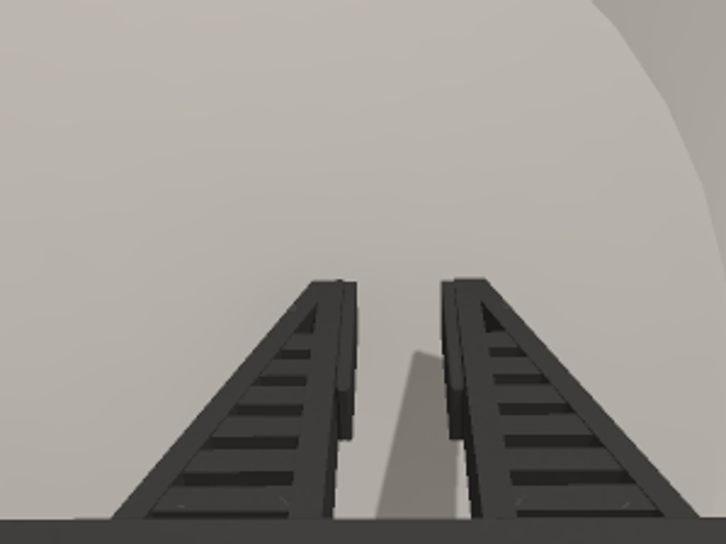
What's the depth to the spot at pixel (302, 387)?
About 80 mm
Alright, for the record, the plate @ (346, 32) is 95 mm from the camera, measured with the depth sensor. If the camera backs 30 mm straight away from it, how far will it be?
125 mm
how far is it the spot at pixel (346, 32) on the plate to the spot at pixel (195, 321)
About 34 mm
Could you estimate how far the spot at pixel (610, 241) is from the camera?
About 105 mm
